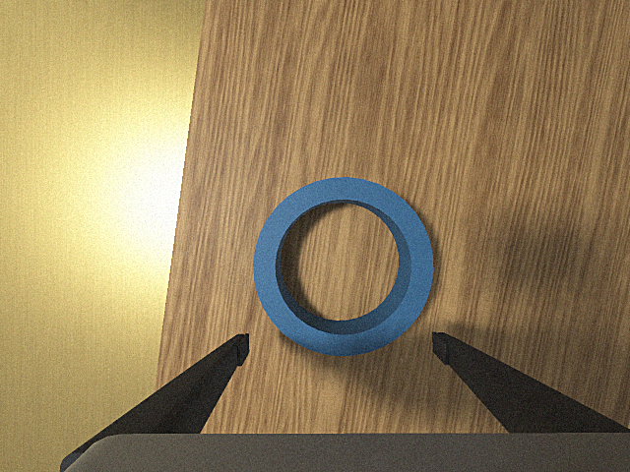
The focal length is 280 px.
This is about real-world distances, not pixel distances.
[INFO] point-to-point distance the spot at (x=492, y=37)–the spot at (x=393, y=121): 80mm
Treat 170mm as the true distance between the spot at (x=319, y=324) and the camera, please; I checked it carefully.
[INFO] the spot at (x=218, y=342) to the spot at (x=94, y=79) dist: 186mm
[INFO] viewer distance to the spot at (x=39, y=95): 180mm
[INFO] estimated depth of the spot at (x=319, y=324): 170mm
